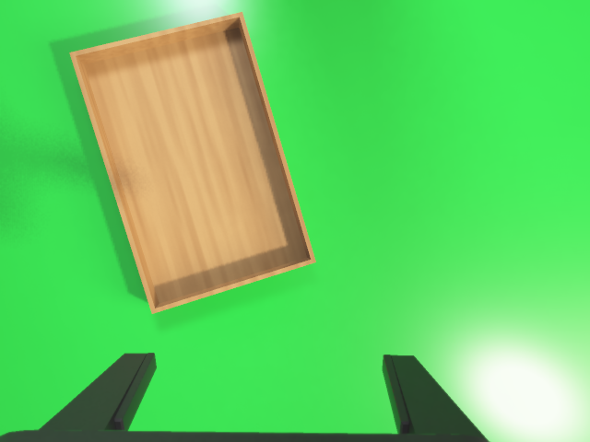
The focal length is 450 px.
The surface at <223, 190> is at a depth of 23.3 centimetres.
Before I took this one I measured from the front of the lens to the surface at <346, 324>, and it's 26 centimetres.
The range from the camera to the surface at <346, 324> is 26 centimetres.
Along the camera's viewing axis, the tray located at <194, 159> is 24.4 centimetres out.
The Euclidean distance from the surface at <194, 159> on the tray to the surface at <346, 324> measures 12.6 centimetres.
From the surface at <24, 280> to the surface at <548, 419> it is 31.4 centimetres.
